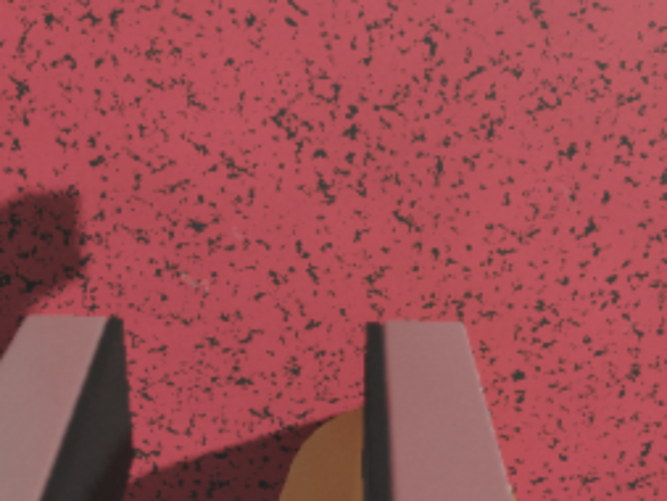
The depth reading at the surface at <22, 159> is 25.6 centimeters.
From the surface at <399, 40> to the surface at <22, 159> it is 8.4 centimeters.
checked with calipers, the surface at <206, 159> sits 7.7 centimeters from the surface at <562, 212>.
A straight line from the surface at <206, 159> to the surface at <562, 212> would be 7.7 centimeters long.
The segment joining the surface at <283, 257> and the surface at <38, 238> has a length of 5.4 centimeters.
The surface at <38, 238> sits 26.3 centimeters from the camera.
